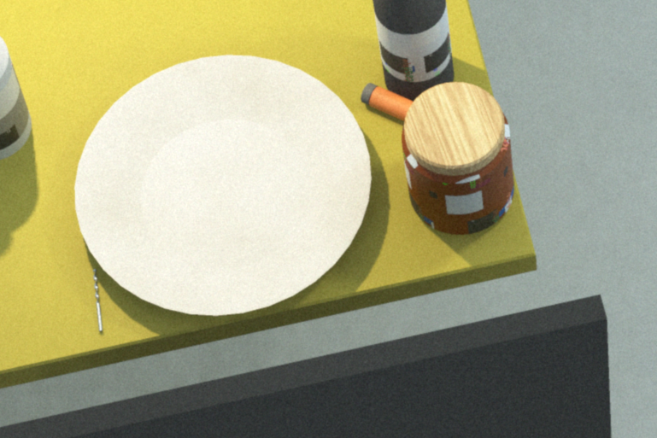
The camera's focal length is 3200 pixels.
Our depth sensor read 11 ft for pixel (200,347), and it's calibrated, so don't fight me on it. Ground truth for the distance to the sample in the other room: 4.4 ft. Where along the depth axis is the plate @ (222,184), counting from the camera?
about 8.9 ft
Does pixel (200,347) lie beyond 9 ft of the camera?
yes
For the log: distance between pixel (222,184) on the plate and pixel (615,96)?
about 2.8 ft
